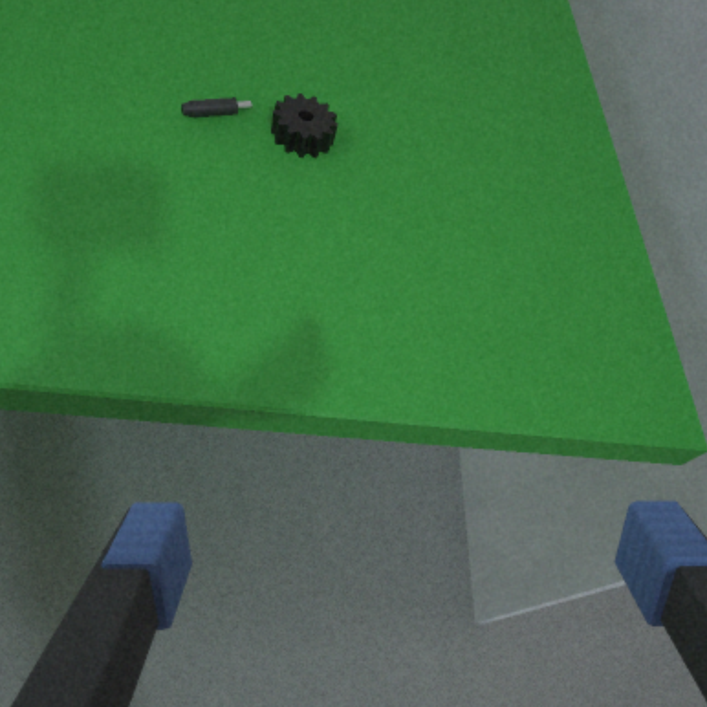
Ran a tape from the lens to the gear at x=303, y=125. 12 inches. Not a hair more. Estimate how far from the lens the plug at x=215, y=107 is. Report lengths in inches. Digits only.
12
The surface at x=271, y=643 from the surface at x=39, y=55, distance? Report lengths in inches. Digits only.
27
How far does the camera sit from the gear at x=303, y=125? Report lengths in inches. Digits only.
12
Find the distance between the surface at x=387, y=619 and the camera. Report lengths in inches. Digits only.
32
